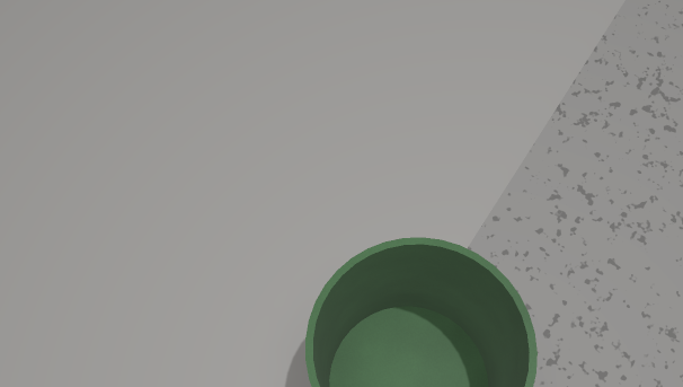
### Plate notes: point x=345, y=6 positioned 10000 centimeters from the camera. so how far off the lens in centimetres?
10000 centimeters can't be right. It looks like about 46 centimeters.

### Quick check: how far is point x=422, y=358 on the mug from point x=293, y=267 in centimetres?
8.7 centimeters.

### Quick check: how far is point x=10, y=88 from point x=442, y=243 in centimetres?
31.6 centimeters.

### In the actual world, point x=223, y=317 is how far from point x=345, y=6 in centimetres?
21.8 centimeters.

